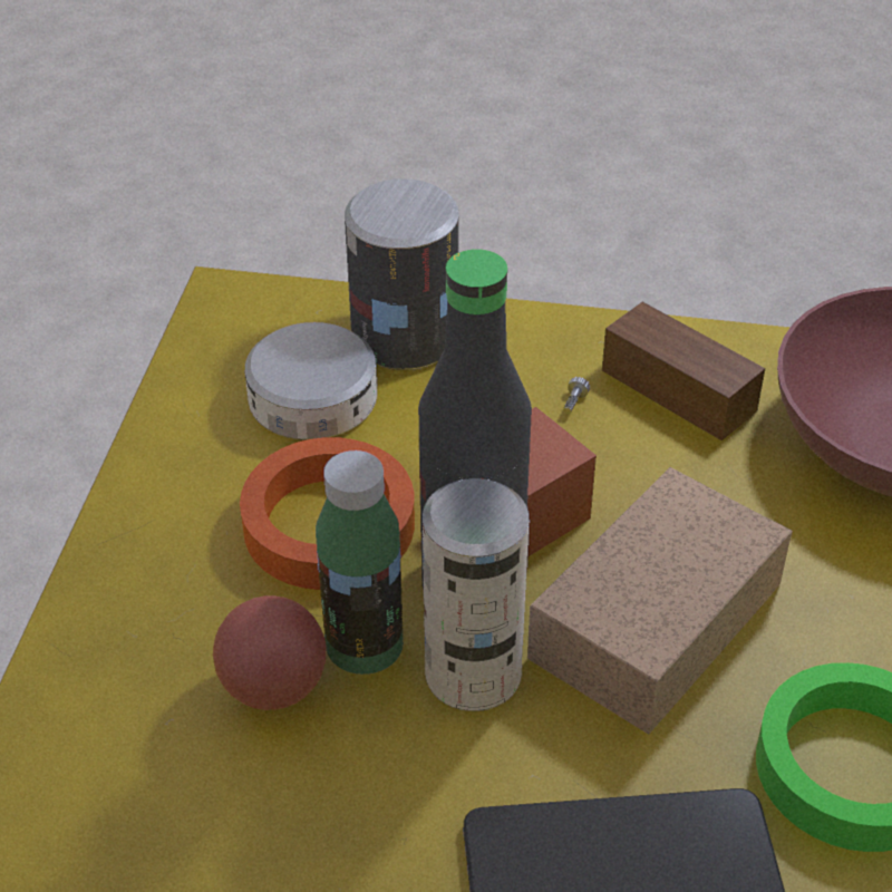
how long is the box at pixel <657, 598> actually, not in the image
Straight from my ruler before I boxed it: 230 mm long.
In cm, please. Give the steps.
Physical span = 23.0 cm (from the question)
Answer: 23.0 cm
